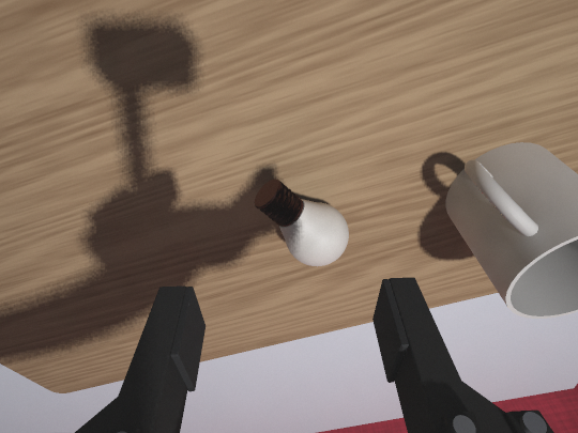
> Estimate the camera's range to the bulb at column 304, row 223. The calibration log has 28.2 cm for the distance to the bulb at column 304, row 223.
28.2 cm.
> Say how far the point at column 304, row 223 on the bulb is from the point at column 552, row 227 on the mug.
17.1 cm.
